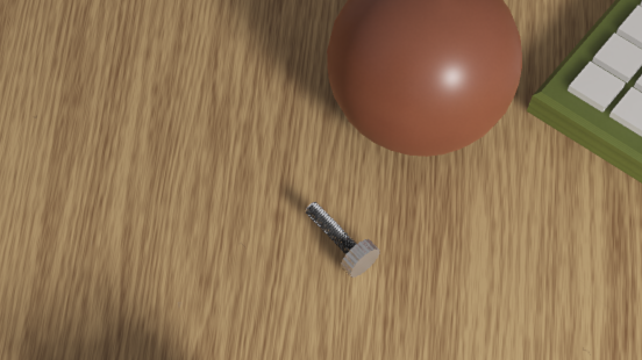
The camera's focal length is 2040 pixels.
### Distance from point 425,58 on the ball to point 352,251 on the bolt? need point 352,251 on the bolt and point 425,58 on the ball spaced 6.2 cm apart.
Roughly 7.4 cm.

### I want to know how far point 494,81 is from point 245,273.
~11.3 cm

